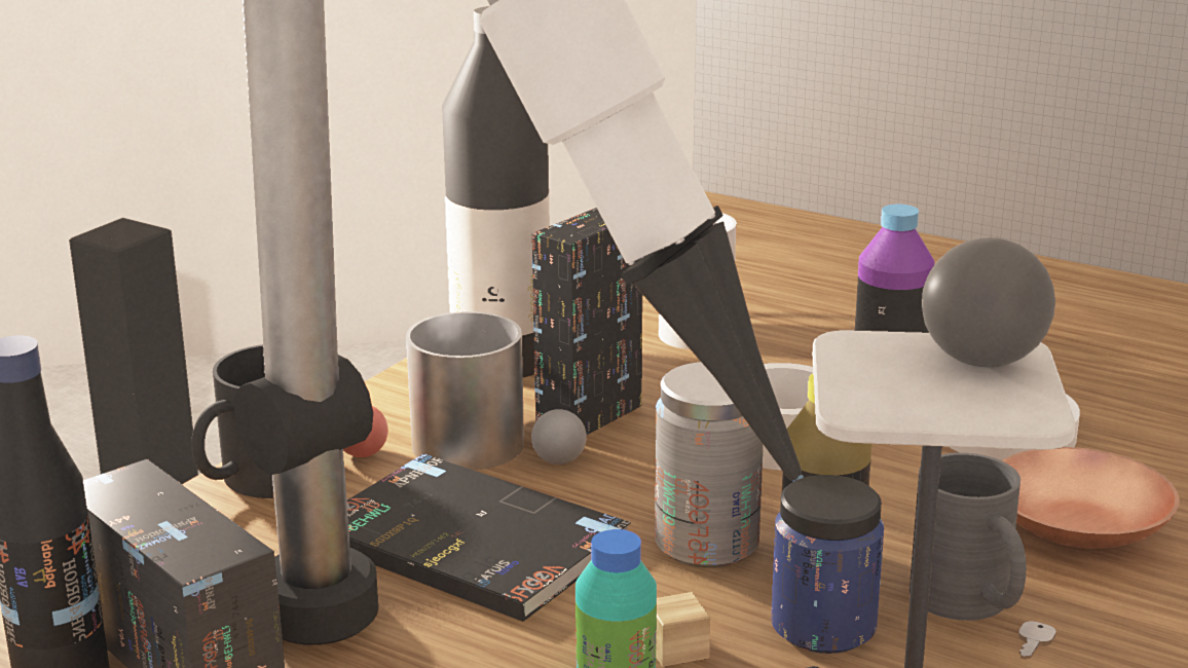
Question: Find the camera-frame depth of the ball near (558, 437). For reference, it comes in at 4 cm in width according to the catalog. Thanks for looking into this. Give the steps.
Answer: Real size = 4.0 cm (from the question)
Edge pixels: (539, 456), (578, 417)
Apparent size = √((578 − 539)² + (456 − 417)²) = 55 px
Focal length ≈ 1780 px
Depth = focal length × real size / apparent size = 1780 × 4.0 / 55 = 129.5 cm
